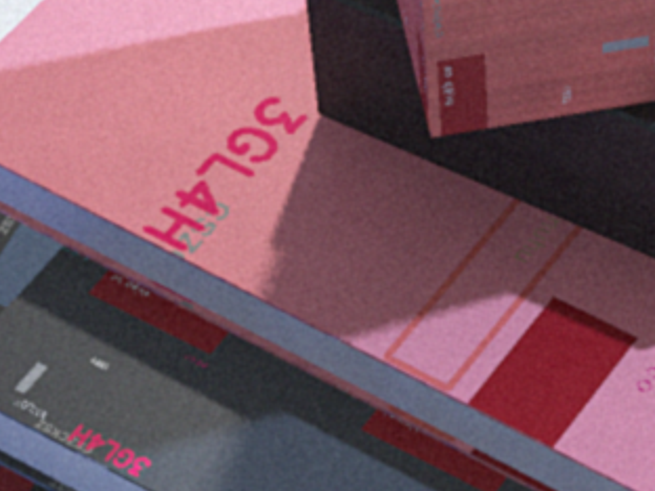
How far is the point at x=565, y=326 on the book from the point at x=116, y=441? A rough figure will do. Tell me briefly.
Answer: Roughly 3 in.
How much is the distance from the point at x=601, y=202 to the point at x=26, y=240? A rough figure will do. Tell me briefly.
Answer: Roughly 6 in in a straight line.
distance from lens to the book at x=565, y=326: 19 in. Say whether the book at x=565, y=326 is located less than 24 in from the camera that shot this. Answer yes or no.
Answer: Yes
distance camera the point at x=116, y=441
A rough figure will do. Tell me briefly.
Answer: The camera is 19 in from the point at x=116, y=441.
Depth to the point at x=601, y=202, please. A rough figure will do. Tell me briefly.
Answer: The camera is 19 in from the point at x=601, y=202.
